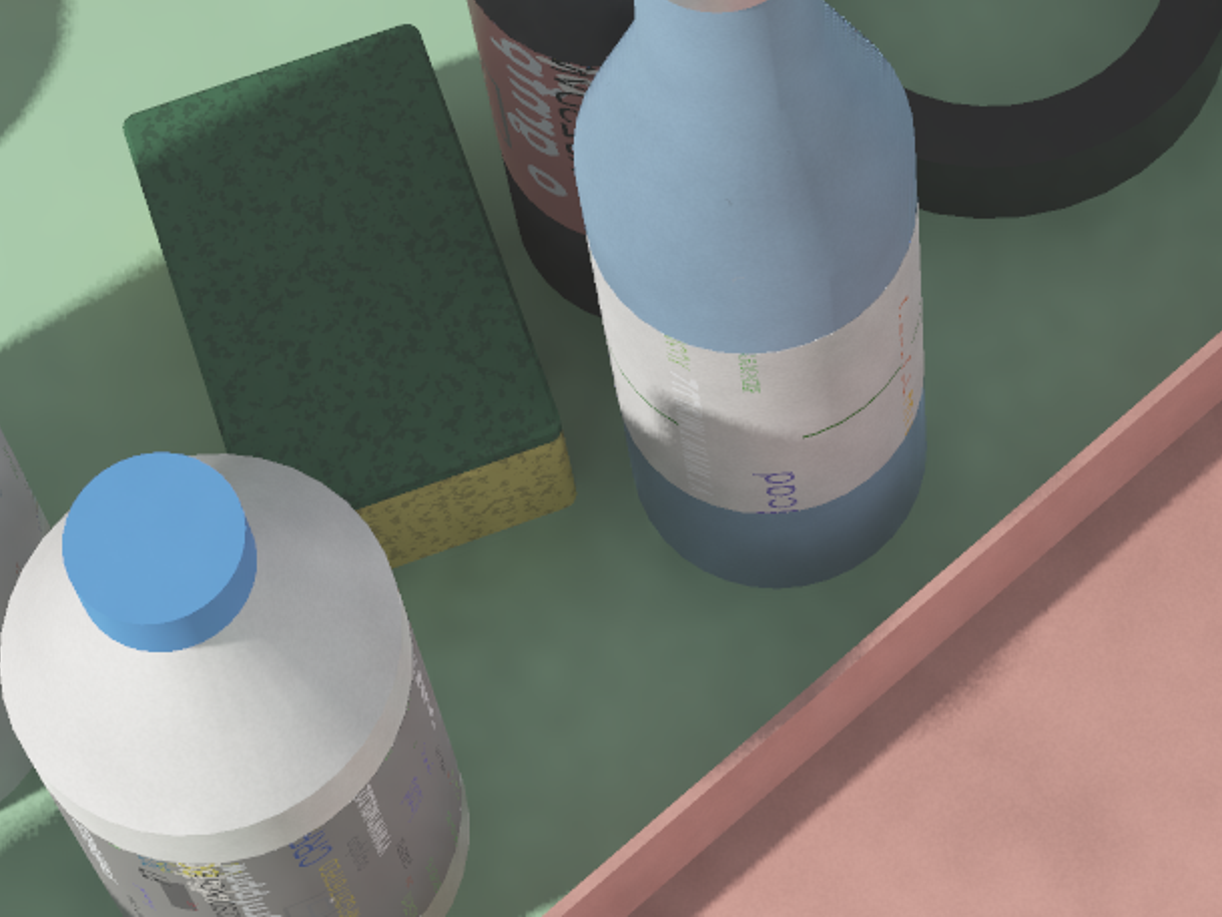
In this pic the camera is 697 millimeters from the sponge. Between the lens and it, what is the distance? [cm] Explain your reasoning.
Distance ≈ 69.7 cm (given)
There's nothing to calculate: the depth is 69.7 cm.
